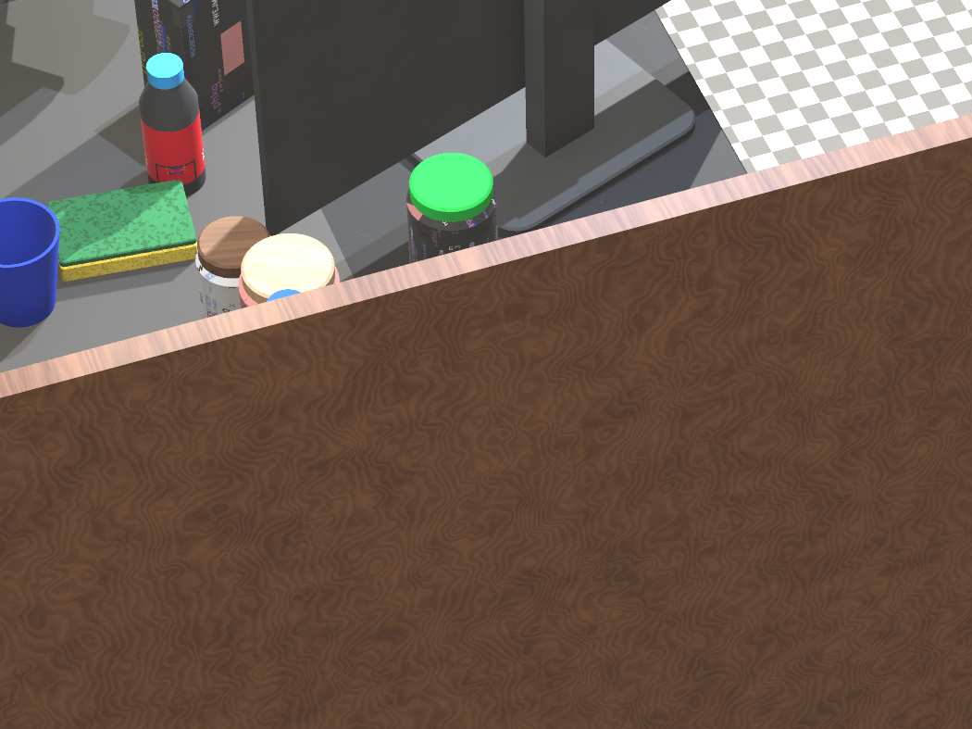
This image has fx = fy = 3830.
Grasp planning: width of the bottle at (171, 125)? around 0.05 m
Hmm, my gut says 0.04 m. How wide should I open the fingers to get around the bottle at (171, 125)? around 0.05 m
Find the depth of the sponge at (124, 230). around 3.18 m
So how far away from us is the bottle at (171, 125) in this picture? around 3.17 m
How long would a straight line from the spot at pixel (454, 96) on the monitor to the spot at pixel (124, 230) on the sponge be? around 0.3 m
